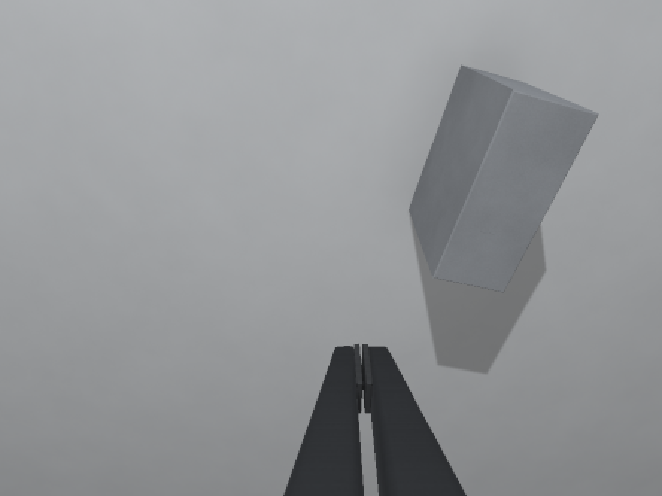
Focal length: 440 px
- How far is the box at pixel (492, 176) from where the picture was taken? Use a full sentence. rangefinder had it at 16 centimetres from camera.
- The camera sees the box at pixel (492, 176) at a depth of 16 centimetres.
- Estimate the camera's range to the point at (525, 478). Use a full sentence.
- The distance from the camera to the point at (525, 478) is 36.4 centimetres.
